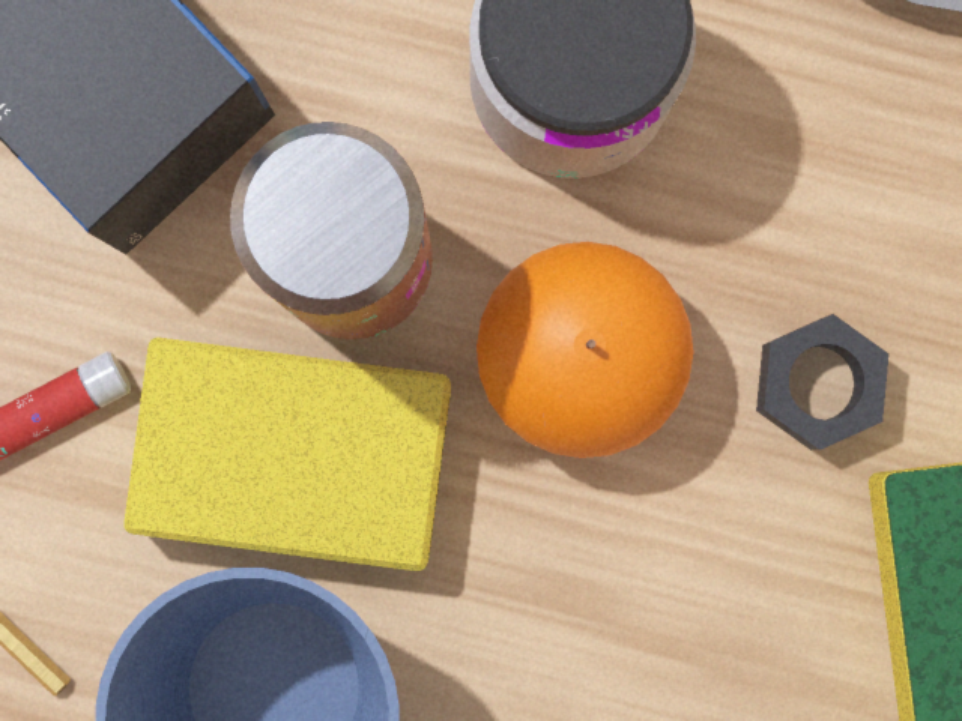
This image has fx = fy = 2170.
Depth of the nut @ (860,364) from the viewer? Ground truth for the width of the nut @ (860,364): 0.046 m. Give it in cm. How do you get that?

Physical span = 4.6 cm (as stated)
Edge pixels: (757, 412), (887, 353)
Apparent span = √((887 − 757)² + (412 − 353)²) = 143 px
Distance from the camera = focal length × physical span ÷ apparent span = 2170 × 4.6 ÷ 143 = 69.8 cm
